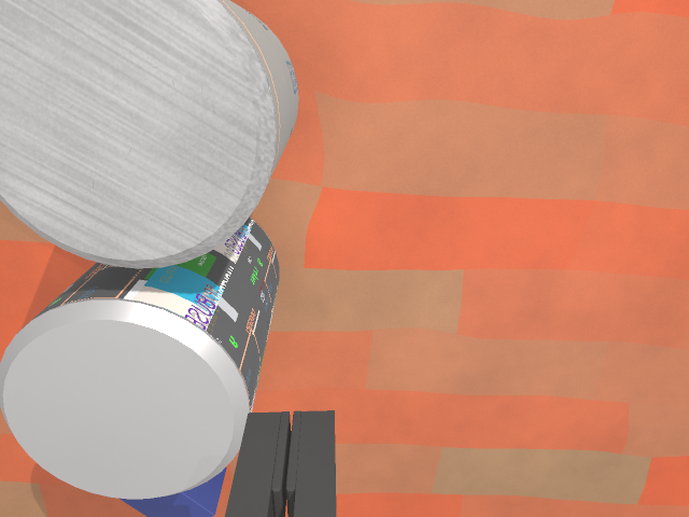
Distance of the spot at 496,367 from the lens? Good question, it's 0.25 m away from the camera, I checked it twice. 0.25 m
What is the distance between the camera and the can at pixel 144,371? 0.12 m
